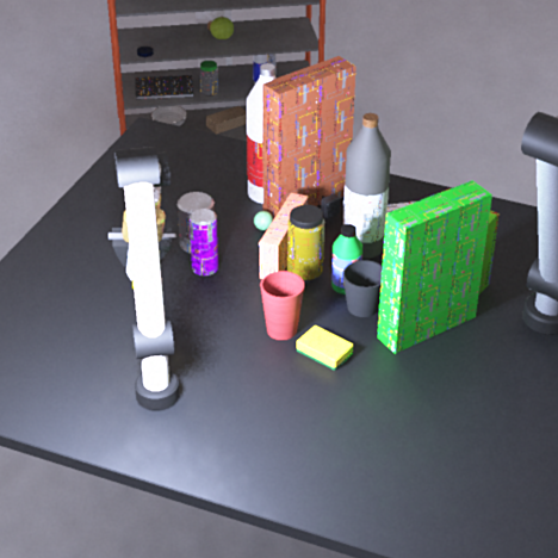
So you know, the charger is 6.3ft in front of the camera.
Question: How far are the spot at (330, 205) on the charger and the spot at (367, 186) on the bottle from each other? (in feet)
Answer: 0.5

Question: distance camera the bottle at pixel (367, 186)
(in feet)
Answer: 5.8

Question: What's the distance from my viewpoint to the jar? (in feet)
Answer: 5.8

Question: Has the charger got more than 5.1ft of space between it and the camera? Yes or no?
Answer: yes

